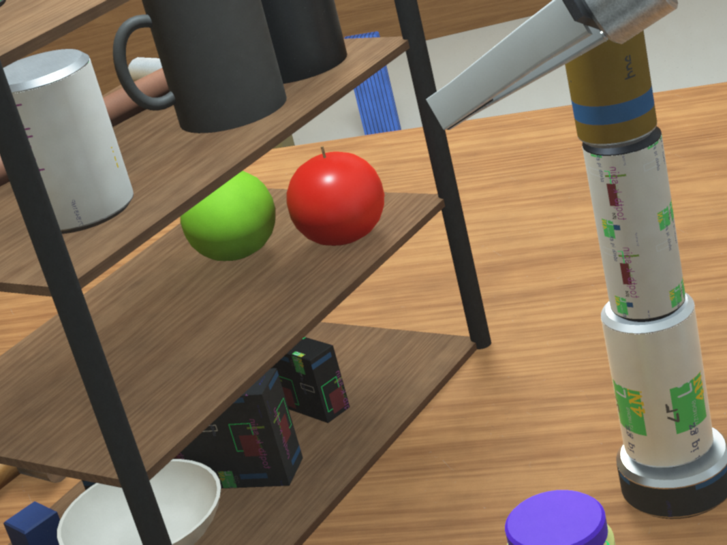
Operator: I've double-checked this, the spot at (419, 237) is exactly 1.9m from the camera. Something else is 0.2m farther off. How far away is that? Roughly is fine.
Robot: Going by the figure you gave, it's 2.1m.
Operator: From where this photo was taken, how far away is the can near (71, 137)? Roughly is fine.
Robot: The can near (71, 137) sits 1.13m from the camera.
